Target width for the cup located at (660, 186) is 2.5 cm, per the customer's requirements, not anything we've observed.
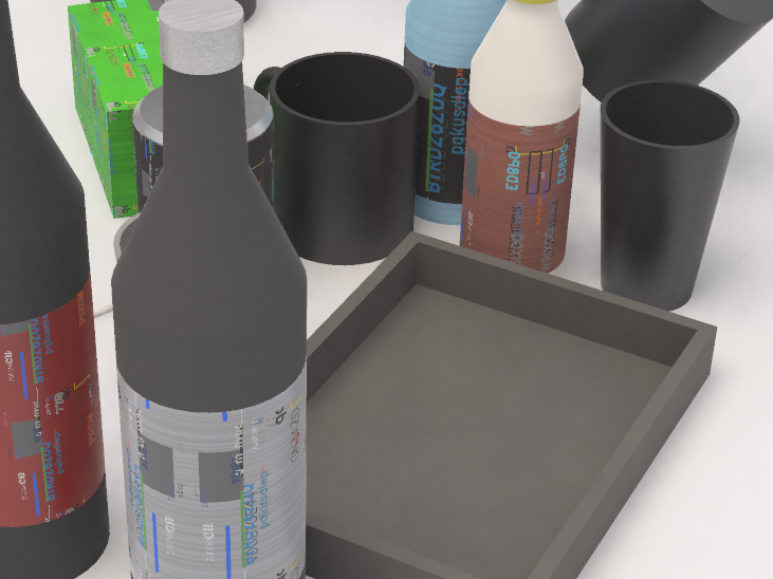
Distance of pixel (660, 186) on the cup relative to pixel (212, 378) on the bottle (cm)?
35.5
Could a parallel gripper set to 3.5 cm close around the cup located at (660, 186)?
no
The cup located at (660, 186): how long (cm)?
12.1
